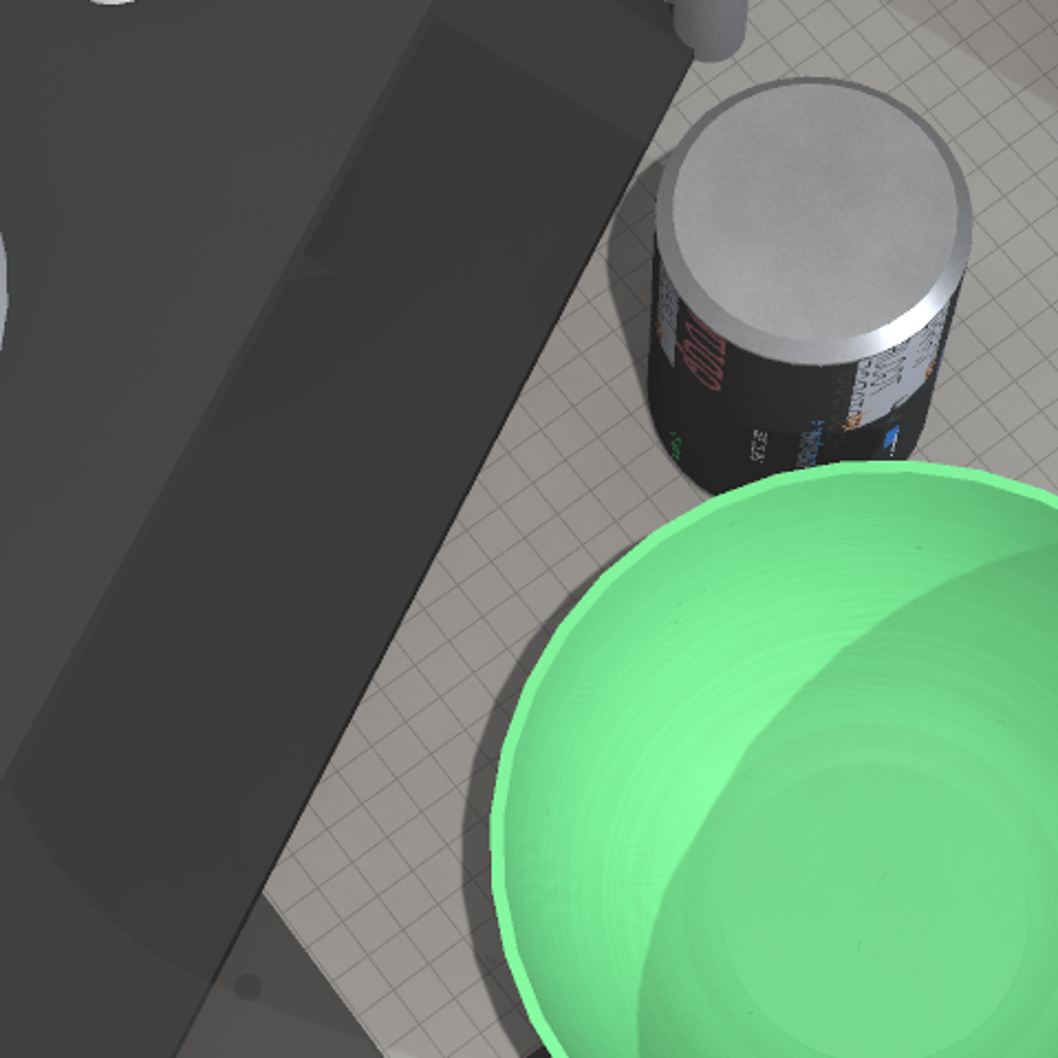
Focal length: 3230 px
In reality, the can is 70 mm wide.
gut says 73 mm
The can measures 70 mm across.
